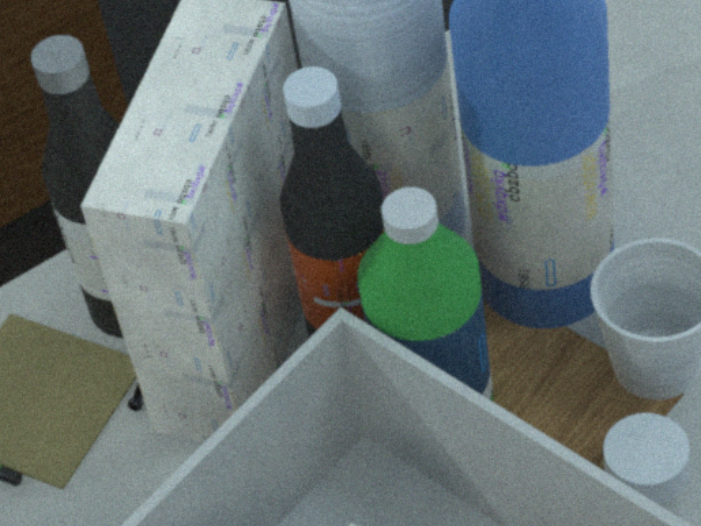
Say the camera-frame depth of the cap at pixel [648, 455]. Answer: approx. 1283 mm
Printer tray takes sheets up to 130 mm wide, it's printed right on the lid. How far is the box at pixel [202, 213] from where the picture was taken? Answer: approx. 1197 mm
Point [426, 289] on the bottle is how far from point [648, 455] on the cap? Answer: approx. 175 mm
